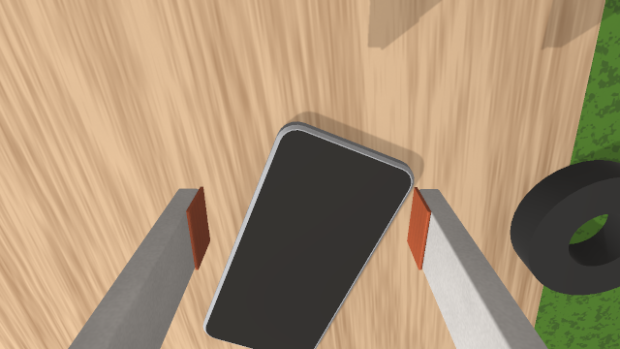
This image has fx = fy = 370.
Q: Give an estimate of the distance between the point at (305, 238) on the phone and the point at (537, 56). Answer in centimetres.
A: 13.8 cm
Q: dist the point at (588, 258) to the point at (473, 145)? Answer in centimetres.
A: 9.1 cm
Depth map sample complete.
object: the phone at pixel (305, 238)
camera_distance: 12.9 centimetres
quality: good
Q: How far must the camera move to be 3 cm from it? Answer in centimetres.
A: 9.9 cm
